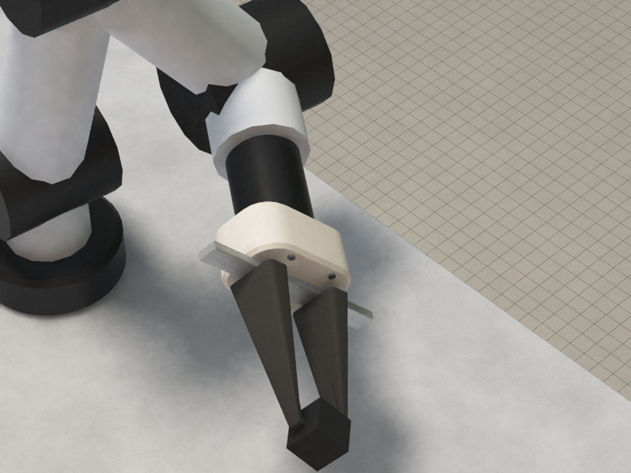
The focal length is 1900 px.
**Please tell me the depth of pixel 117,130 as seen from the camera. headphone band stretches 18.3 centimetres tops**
about 144.4 centimetres

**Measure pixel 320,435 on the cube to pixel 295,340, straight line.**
about 26.4 centimetres

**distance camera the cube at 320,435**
about 103.2 centimetres

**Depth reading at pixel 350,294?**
about 132.3 centimetres

